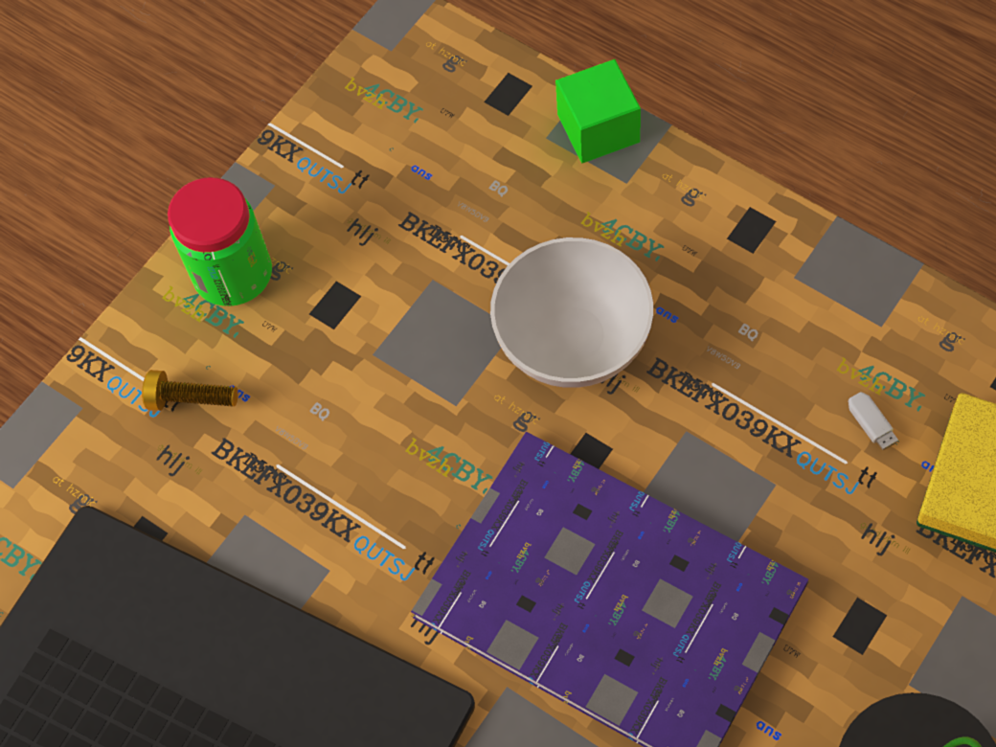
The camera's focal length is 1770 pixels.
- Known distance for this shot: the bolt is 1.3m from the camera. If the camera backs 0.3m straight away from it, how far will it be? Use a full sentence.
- That comes to 1.6m.
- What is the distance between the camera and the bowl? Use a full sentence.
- The distance between the lens and the bowl is 1.35m.
